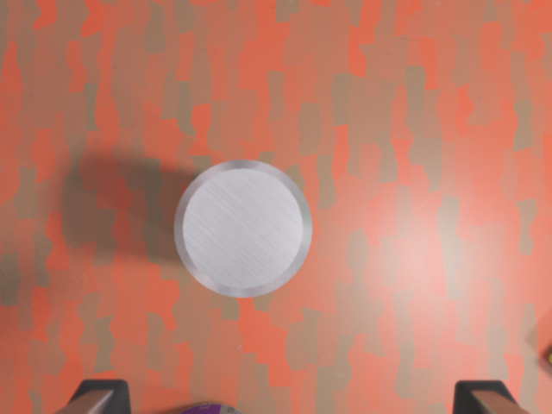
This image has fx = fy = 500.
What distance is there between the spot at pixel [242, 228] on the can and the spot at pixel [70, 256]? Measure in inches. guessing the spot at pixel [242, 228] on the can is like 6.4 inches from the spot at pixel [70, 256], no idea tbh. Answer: 7
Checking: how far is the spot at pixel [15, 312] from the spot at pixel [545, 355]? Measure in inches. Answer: 13.4
